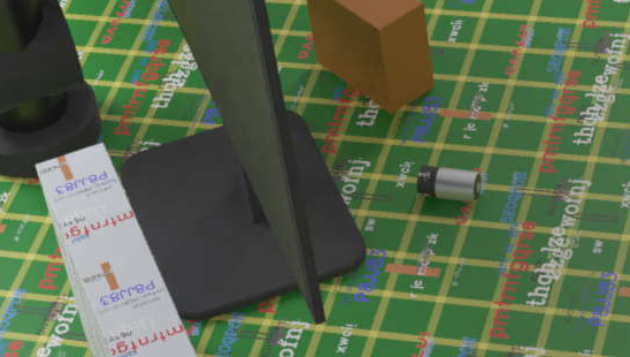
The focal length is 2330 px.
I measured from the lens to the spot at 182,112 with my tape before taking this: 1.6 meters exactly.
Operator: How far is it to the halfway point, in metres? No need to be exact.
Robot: Going by the figure you gave, it's 0.8 meters.
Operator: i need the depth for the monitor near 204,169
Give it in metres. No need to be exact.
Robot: The camera is 1.5 meters from the monitor near 204,169.
